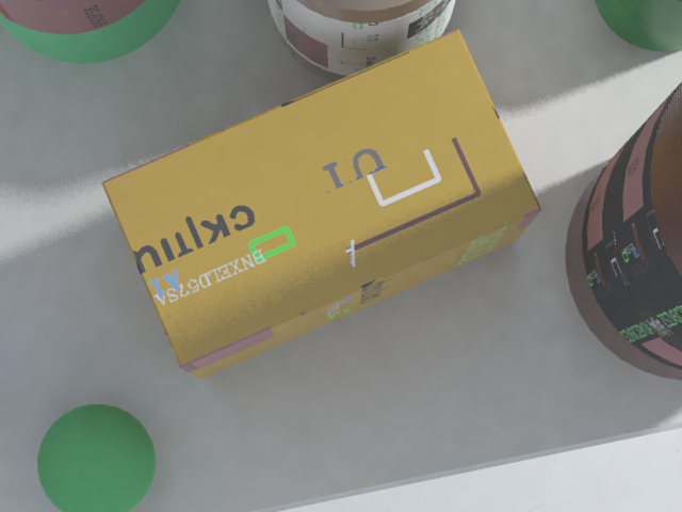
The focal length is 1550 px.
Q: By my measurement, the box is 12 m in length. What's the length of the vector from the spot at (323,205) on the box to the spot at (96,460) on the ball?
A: 11.4 cm
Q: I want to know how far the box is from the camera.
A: 48.5 cm
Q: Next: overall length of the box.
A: It looks closer to 12.2 cm, so I'd double-check that 12 m.
